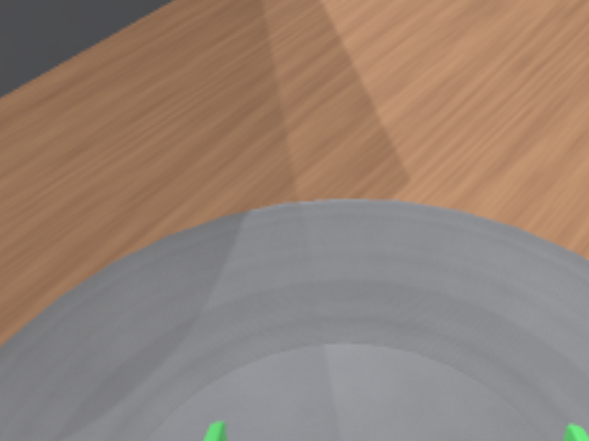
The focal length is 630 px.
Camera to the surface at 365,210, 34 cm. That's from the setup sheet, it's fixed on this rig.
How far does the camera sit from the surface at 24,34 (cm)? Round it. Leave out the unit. 82
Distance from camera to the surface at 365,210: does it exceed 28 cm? Yes
